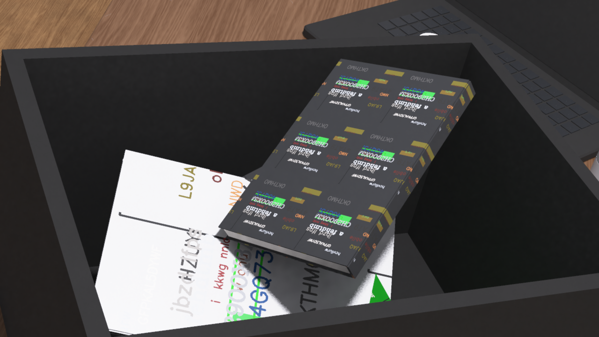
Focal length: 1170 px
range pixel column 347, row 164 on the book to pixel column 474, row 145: 19.2 centimeters
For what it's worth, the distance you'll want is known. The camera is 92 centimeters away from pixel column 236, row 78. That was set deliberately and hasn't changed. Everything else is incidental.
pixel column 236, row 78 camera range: 92 centimeters
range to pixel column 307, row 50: 92.7 centimeters
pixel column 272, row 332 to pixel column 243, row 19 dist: 74.6 centimeters
